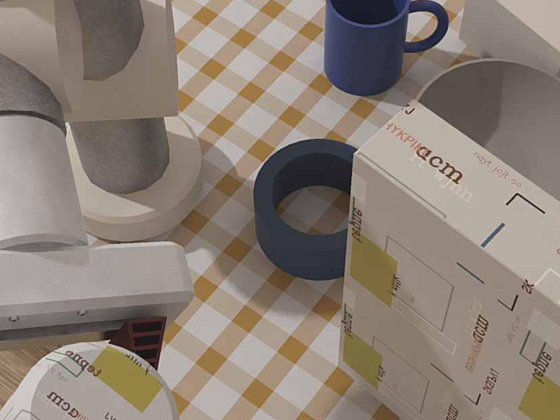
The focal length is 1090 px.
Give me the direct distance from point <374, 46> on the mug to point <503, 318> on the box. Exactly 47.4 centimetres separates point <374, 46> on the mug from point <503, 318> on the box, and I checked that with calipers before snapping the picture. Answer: 47.4 centimetres
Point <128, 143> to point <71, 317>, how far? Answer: ~35.9 centimetres
